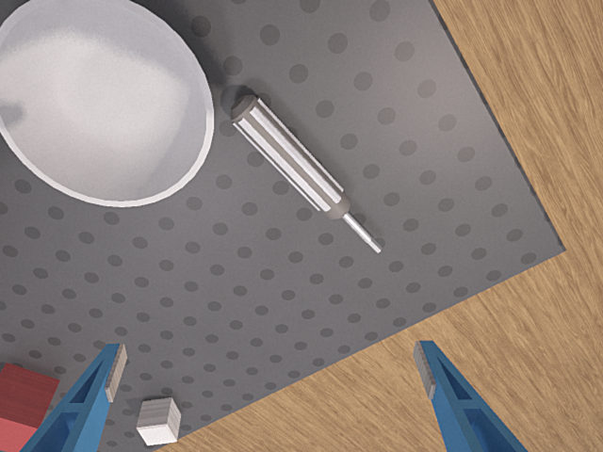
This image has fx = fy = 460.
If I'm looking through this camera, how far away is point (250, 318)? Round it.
About 11 in.
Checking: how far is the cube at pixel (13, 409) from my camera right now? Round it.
About 11 in.
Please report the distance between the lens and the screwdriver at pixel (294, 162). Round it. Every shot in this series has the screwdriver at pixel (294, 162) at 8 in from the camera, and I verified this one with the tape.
8 in.
